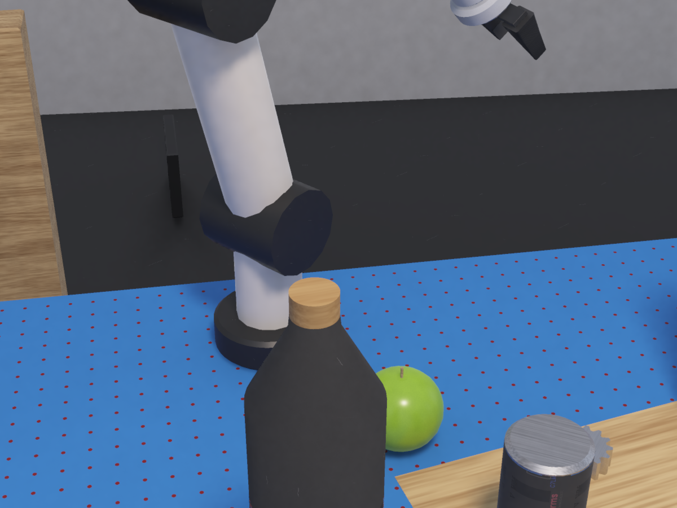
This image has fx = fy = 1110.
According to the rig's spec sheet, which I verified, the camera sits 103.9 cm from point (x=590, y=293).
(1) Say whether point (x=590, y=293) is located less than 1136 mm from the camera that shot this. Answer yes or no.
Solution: yes
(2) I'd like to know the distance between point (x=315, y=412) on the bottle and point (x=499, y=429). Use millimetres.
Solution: 350
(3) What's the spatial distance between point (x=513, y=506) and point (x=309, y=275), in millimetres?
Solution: 402
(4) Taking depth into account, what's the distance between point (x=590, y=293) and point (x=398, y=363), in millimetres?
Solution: 213
